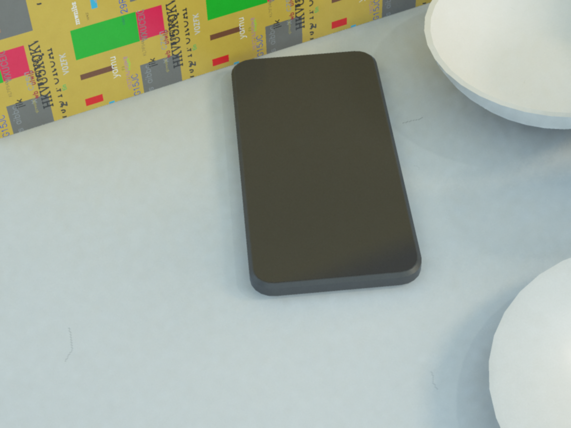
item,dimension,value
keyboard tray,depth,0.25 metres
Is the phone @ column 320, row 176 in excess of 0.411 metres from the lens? Yes.
